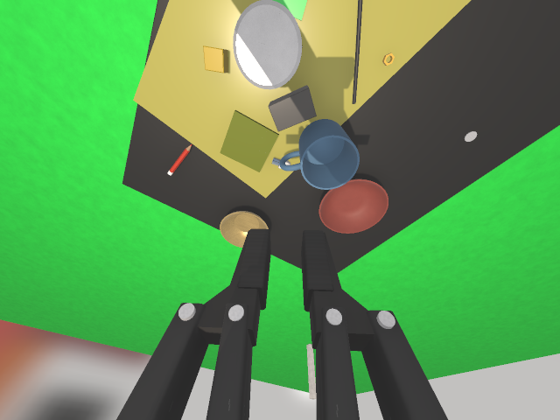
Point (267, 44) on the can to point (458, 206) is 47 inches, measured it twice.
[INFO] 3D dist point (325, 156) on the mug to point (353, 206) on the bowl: 4.5 inches
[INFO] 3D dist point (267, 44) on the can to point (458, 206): 47 inches
